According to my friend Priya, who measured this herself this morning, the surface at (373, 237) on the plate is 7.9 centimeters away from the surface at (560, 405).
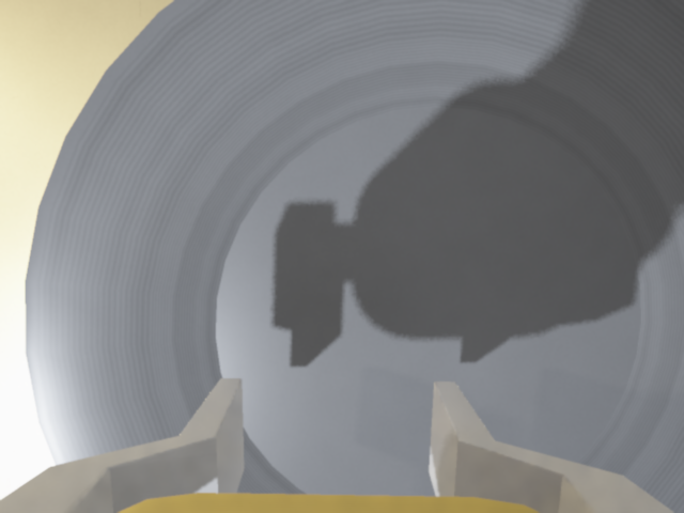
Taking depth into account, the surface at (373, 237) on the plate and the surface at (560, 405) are 7.9 centimeters apart.
